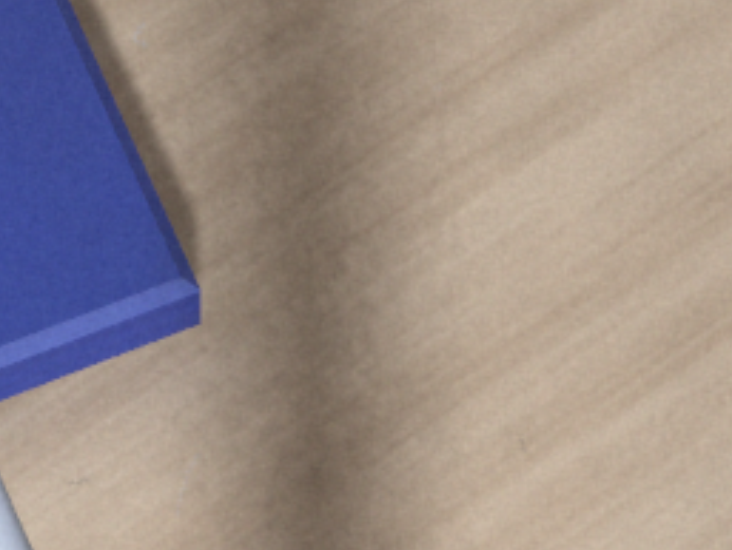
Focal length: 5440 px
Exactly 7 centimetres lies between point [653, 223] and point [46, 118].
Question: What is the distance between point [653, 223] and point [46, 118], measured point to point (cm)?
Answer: 7 centimetres

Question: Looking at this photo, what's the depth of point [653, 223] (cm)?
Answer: 62 centimetres

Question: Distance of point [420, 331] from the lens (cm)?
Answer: 61 centimetres

